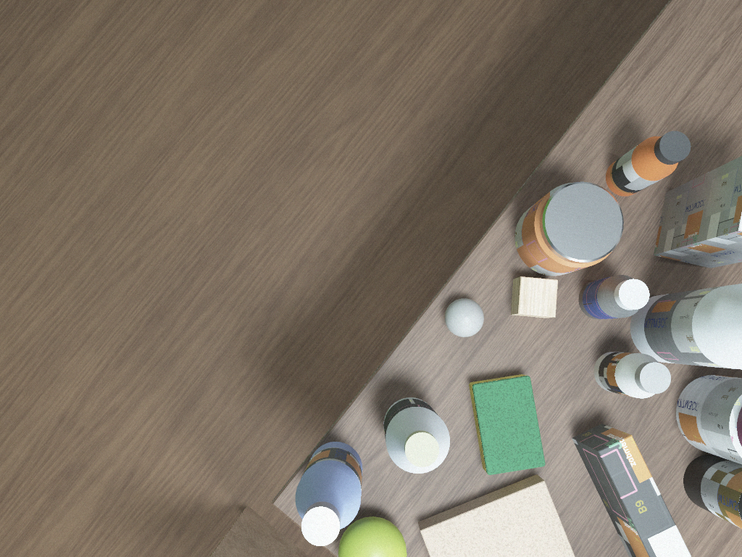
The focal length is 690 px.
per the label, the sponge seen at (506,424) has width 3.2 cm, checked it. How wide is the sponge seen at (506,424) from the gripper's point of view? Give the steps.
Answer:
Actual span = 3.2 cm (from the question)
Answer: 3.2 cm
